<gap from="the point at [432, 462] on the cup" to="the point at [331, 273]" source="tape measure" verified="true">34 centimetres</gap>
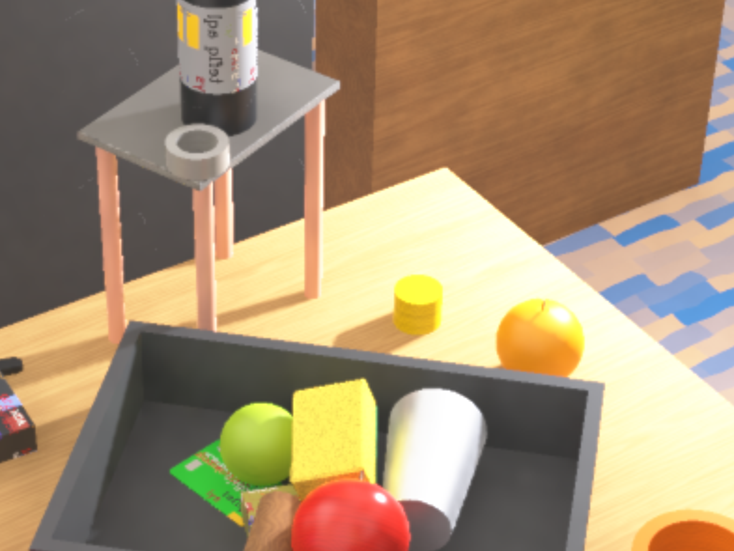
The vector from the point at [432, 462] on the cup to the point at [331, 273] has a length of 34 centimetres.
